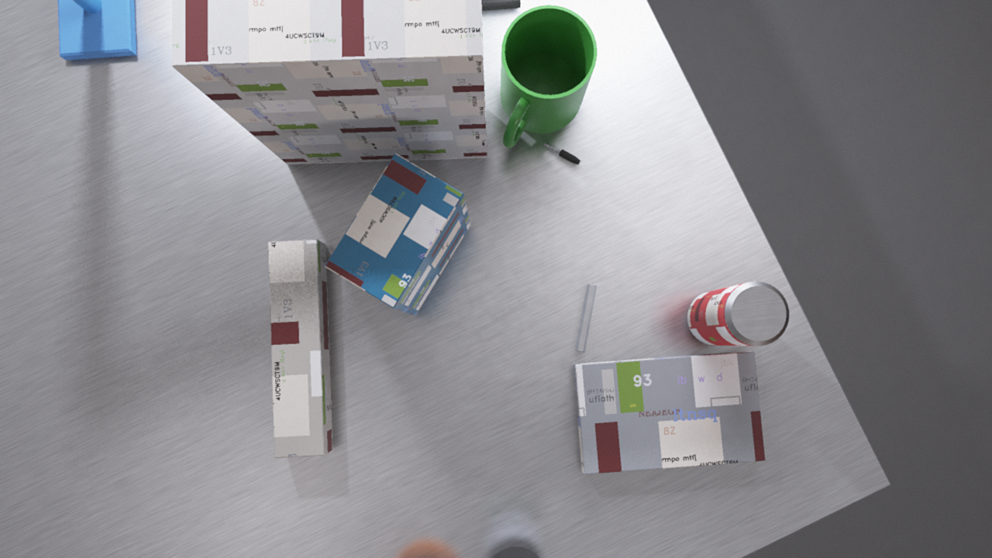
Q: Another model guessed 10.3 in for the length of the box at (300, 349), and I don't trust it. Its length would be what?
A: Approx. 7.9 in
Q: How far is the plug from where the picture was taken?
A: Approx. 30.7 in
